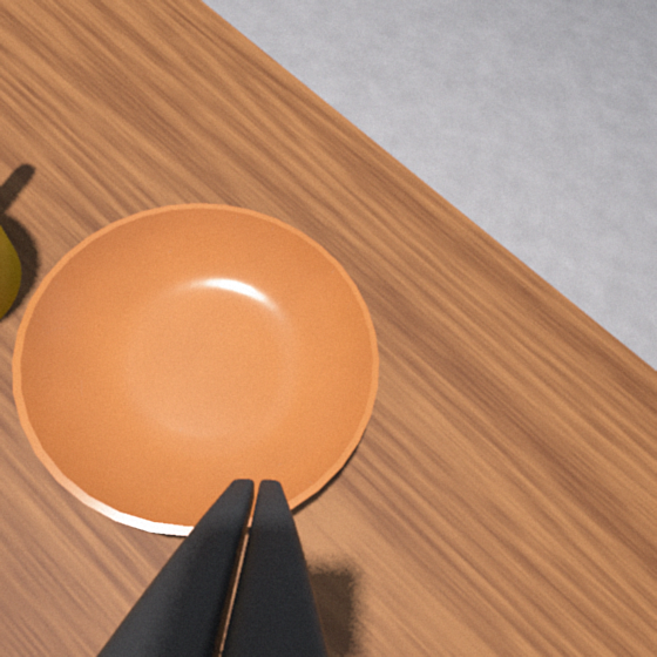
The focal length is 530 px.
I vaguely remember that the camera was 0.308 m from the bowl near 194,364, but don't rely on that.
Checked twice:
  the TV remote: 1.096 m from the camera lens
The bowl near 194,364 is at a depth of 0.258 m.
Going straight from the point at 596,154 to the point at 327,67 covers 0.73 m.
